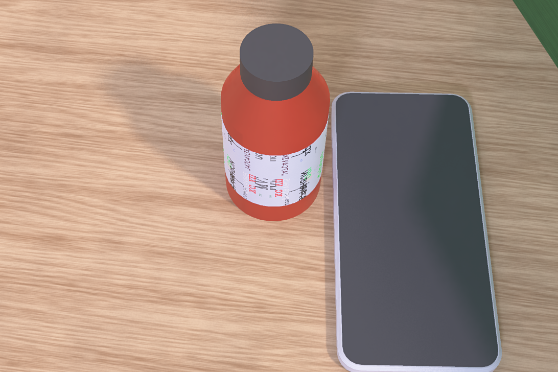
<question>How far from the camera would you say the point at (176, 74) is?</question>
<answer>~47.9 cm</answer>
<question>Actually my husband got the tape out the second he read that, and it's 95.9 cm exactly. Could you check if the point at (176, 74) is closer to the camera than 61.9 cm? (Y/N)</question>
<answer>N</answer>
